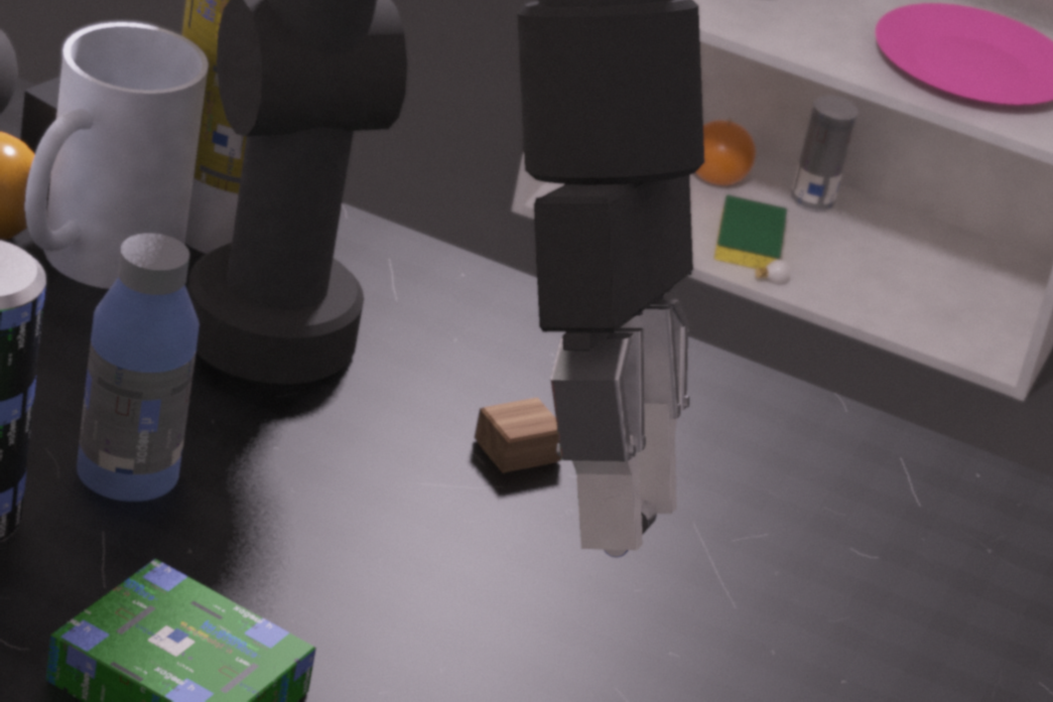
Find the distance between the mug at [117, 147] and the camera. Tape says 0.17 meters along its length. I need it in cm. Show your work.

Real size ≈ 17.0 cm (from the question)
Endpoints: (96, 285), (130, 23)
Size in the image = √((130 − 96)² + (285 − 23)²) = 264 px
Focal length ≈ 2950 px
Depth = focal length × real size ÷ size in the image = 2950 × 17.0 ÷ 264 = 190.0 cm
